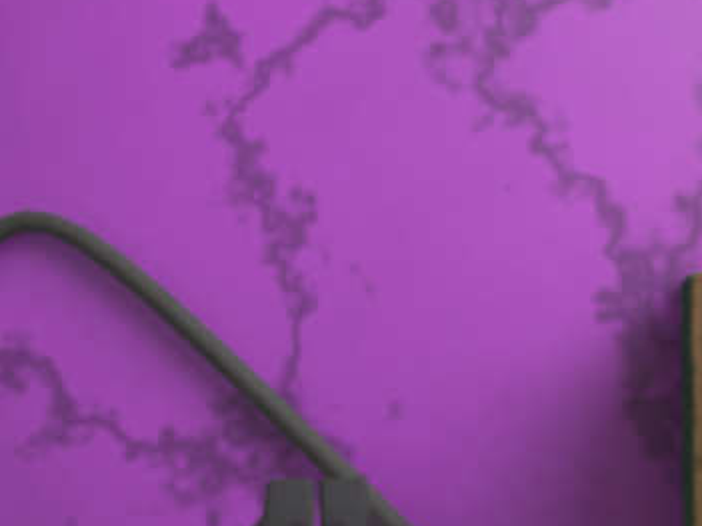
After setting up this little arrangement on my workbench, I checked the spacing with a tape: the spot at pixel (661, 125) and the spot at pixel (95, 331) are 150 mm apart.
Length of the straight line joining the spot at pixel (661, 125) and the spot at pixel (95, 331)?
150 mm
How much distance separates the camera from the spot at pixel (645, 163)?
179 mm
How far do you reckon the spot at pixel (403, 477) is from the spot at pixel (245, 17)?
125 mm
